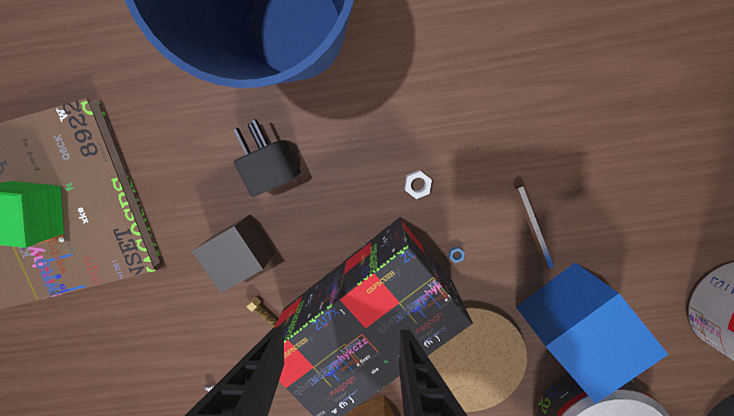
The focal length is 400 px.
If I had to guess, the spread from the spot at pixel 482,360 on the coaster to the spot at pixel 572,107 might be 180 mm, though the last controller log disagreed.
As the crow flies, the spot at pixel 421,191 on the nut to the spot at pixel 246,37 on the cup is 145 mm.
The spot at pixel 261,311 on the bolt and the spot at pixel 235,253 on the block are 59 mm apart.
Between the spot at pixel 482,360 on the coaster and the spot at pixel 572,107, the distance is 188 mm.
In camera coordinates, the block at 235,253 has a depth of 252 mm.
